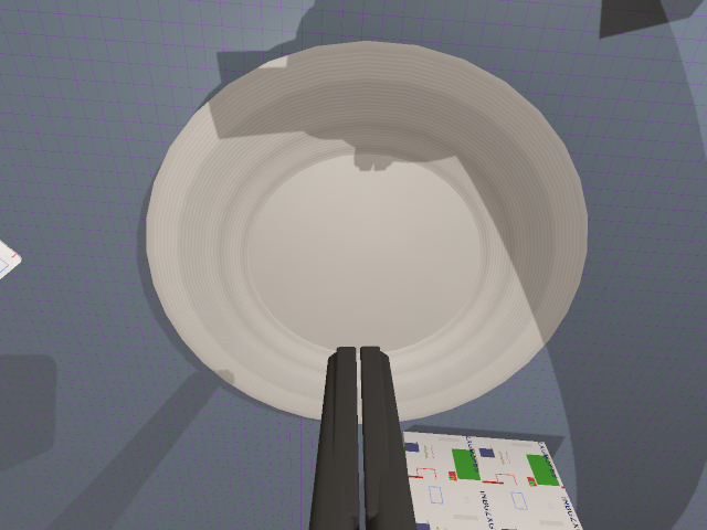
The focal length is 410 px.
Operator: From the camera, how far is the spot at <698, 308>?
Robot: About 235 mm.
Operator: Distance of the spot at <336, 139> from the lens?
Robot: Roughly 181 mm.
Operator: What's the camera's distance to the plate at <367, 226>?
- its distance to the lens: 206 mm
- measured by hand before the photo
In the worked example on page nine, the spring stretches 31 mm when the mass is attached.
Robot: It's 206 mm.
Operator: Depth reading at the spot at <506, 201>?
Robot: That's 192 mm.
